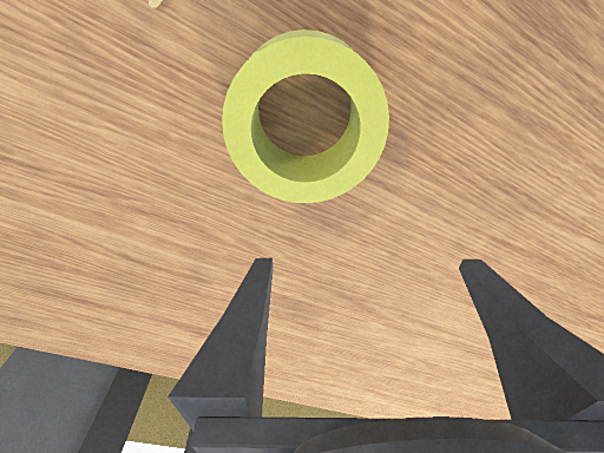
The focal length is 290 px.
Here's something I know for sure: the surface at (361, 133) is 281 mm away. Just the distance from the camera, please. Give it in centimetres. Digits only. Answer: 28.1
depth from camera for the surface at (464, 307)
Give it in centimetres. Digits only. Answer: 55.6
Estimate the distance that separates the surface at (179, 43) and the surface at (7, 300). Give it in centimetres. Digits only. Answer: 57.9
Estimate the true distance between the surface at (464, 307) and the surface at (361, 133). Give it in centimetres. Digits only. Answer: 44.5
